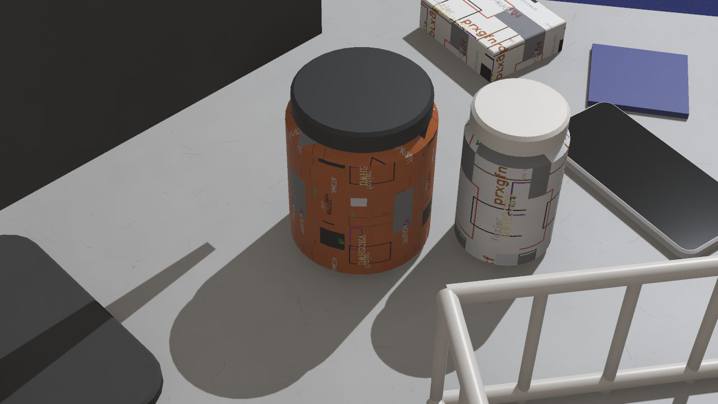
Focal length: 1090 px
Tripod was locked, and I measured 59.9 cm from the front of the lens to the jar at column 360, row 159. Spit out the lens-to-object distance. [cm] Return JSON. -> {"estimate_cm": 59.9}
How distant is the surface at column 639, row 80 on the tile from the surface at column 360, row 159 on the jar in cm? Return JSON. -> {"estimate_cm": 29.7}
